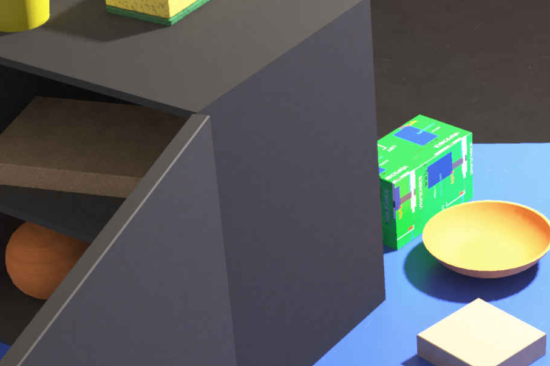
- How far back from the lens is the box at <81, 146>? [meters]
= 1.5
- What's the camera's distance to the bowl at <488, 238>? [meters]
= 1.64
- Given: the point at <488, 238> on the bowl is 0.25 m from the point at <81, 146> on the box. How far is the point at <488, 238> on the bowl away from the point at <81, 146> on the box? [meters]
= 0.25
